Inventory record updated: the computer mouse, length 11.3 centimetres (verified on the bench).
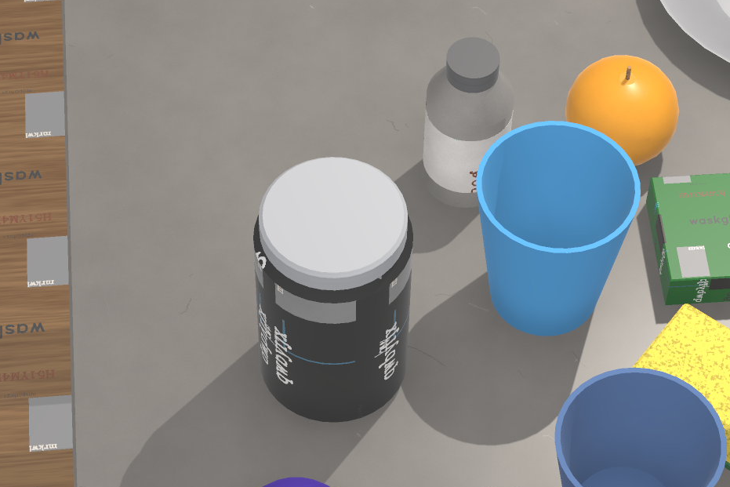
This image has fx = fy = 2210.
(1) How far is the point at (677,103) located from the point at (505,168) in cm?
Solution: 13.6 centimetres
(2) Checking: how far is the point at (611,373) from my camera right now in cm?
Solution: 115.6 centimetres
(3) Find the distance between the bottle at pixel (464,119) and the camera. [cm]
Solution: 125.2 centimetres
